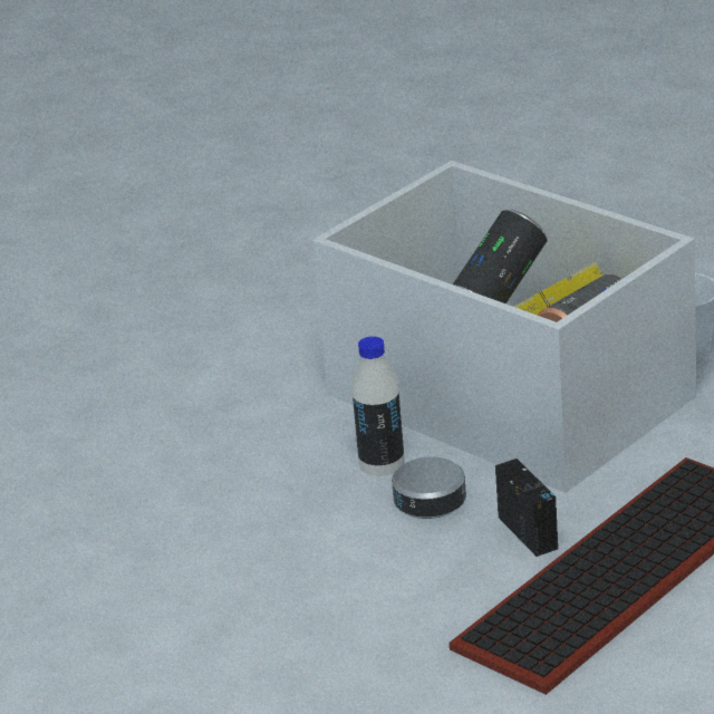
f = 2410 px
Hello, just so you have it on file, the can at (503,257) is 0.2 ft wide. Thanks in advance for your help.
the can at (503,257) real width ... 0.2 ft.
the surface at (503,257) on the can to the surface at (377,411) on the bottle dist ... 0.7 ft.
